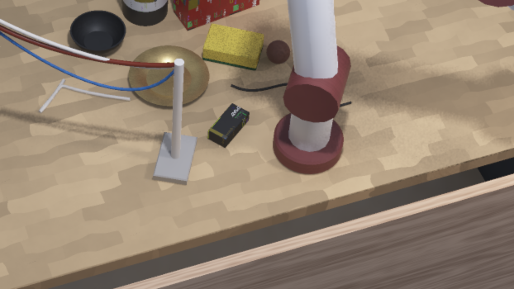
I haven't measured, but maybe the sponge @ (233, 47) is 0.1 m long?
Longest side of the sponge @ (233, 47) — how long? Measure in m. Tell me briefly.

About 0.11 m, I think.

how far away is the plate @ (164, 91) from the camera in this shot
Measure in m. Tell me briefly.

Depth: 2.51 m.

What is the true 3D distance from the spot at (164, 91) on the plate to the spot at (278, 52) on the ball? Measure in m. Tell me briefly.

It's about 0.22 m.

